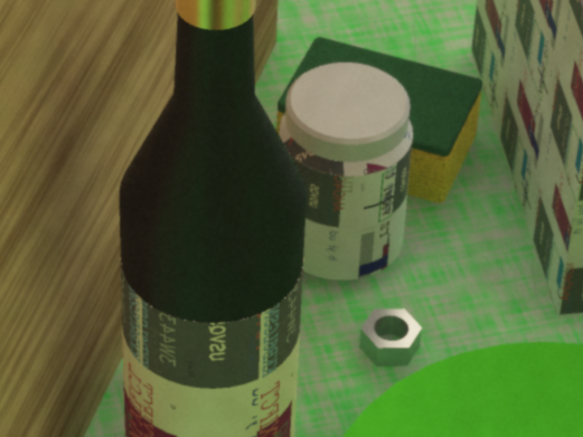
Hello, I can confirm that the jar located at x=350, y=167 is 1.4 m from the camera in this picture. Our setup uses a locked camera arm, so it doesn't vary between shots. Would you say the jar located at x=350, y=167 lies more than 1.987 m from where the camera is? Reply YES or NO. NO
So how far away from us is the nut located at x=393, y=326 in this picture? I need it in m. The z-distance from the camera to the nut located at x=393, y=326 is 1.436 m.
